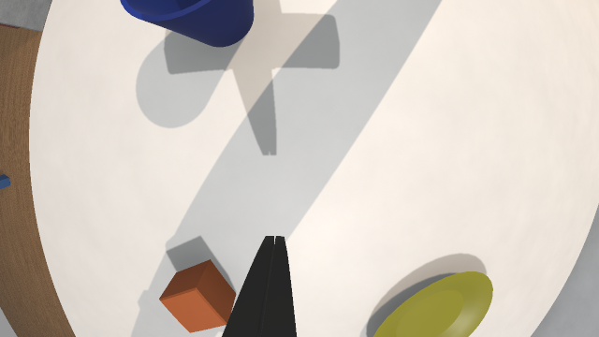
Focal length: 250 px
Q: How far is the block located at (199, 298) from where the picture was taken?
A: 6.7 inches.
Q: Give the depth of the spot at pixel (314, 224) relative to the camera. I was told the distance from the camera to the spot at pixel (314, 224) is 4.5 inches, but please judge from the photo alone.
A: 8.2 inches.
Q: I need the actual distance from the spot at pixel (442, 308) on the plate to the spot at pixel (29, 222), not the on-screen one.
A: 100.4 inches.
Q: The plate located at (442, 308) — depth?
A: 9.4 inches.
